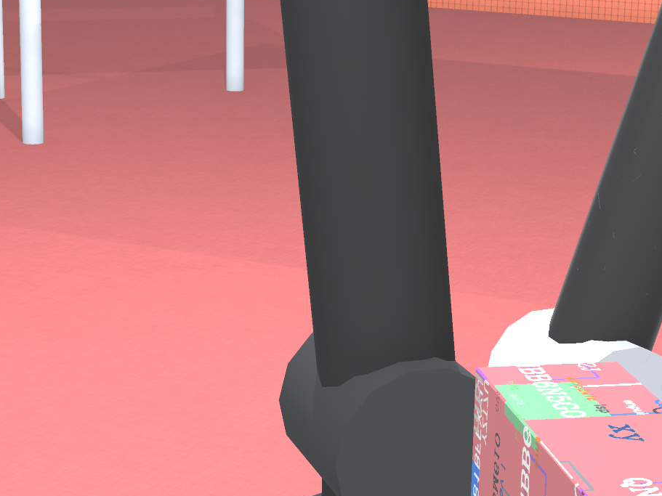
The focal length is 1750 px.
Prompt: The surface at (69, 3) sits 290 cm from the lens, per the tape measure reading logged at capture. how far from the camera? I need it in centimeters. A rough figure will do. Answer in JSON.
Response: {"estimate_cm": 290}

